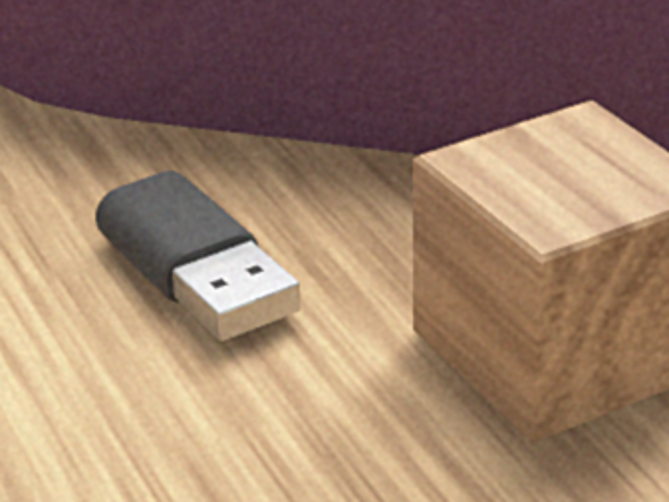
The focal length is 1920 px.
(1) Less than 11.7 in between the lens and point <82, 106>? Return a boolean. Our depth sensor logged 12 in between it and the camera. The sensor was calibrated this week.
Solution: False
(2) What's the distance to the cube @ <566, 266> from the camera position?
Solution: The distance from the camera to the cube @ <566, 266> is 8.7 in.
